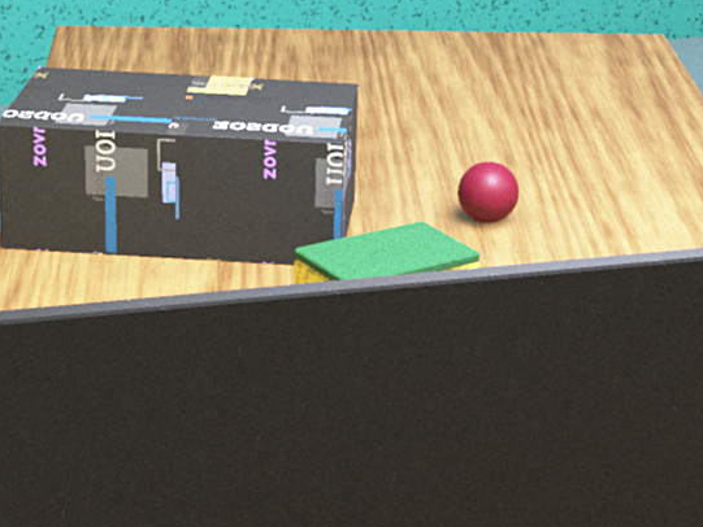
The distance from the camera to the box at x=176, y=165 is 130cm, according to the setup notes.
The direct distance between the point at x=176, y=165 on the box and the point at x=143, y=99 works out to 7.3cm.
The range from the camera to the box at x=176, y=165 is 130cm.
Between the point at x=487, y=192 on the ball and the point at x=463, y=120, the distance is 22.8cm.
